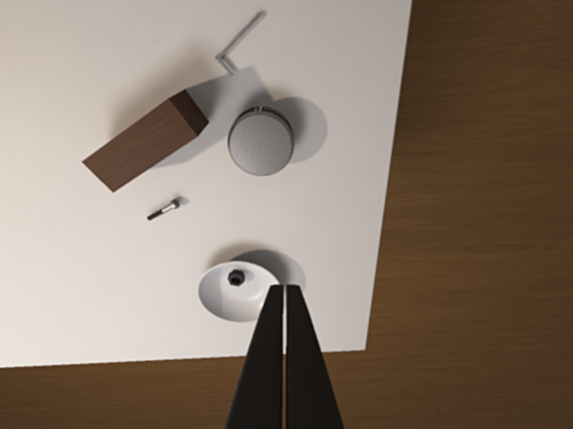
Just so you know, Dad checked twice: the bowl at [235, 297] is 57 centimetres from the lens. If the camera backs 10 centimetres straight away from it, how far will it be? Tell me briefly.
Going by the figure you gave, it's 67 centimetres.
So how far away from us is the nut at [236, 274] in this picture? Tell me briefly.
The nut at [236, 274] has a depth from the camera of 52.4 centimetres.
